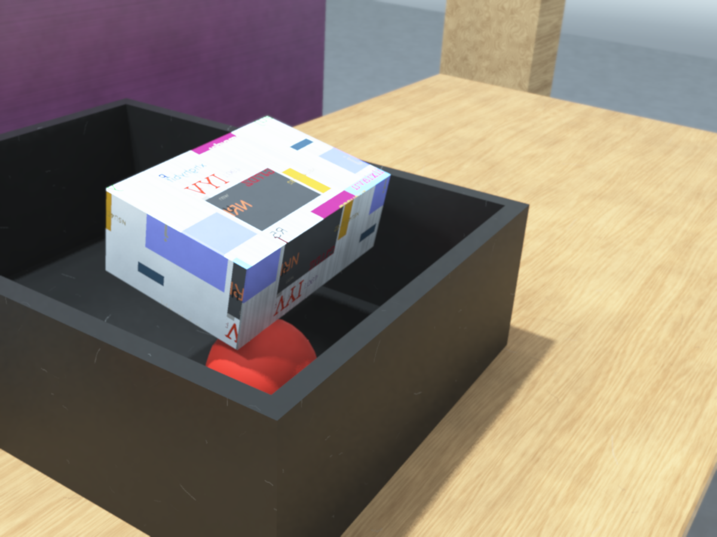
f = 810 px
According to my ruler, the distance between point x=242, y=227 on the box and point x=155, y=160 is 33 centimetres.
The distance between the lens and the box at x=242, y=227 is 50.9 centimetres.
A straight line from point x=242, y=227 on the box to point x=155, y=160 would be 33 centimetres long.
